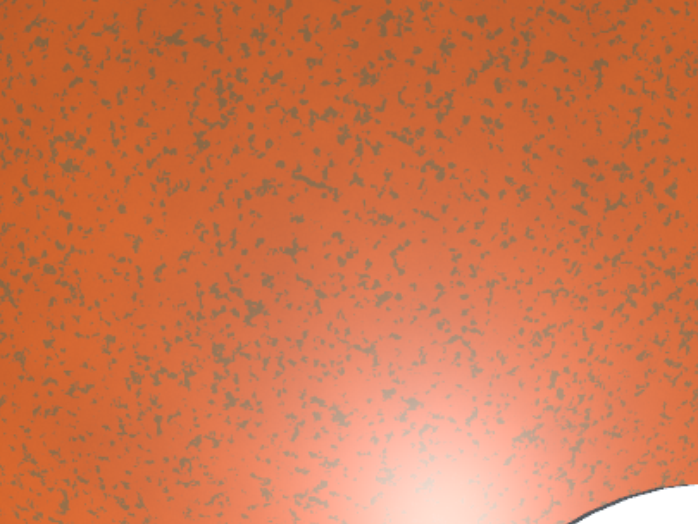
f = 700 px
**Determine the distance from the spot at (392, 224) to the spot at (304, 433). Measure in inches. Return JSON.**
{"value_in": 2.8}

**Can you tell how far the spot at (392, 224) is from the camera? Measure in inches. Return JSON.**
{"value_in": 8}

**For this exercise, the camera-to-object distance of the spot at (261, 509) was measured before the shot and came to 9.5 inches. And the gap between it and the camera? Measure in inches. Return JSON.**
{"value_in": 9.5}

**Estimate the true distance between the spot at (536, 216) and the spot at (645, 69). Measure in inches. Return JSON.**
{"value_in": 2.4}

